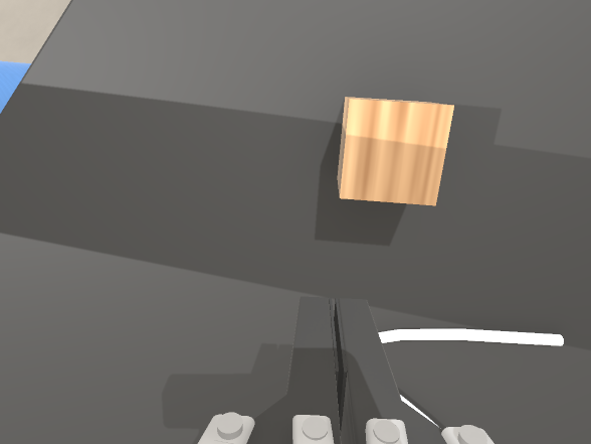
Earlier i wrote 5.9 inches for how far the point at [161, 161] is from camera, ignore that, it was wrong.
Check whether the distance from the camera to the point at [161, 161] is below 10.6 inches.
Yep.

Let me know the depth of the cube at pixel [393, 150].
6.2 inches.

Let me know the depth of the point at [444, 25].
7 inches.

